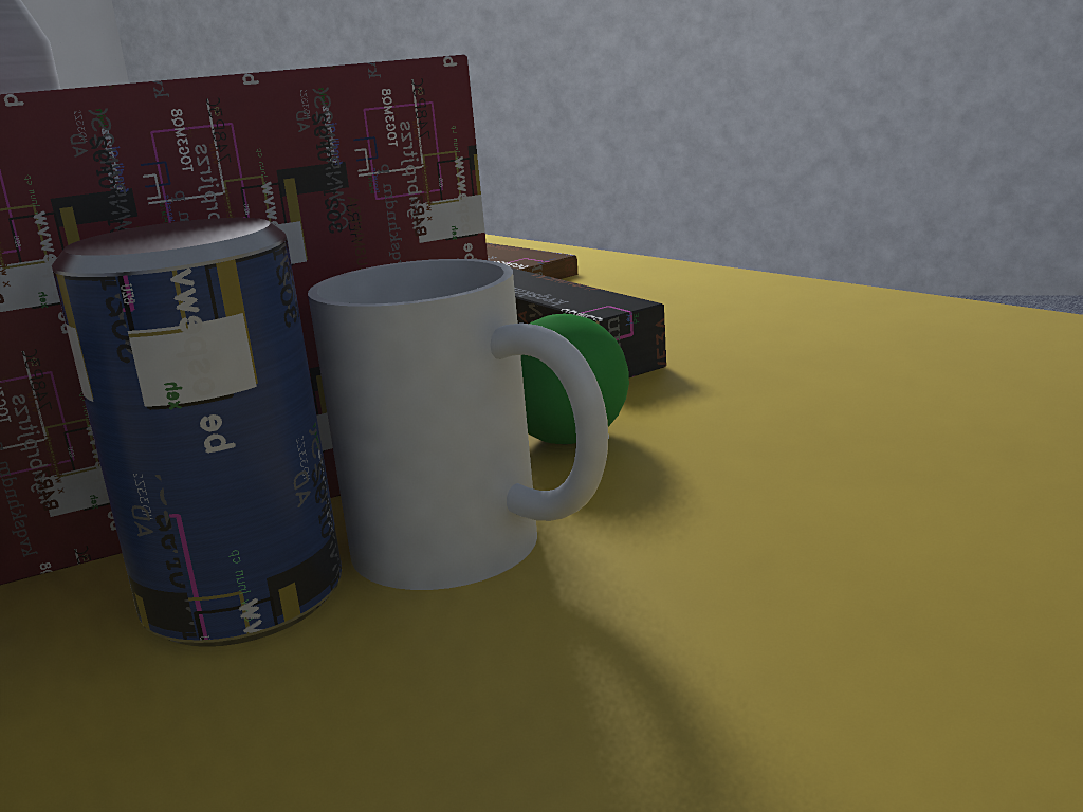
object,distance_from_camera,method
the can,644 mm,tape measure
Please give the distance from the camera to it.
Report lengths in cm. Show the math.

Distance = 64.4 cm (from the question)
No estimate is needed, so the answer is 64.4 cm.
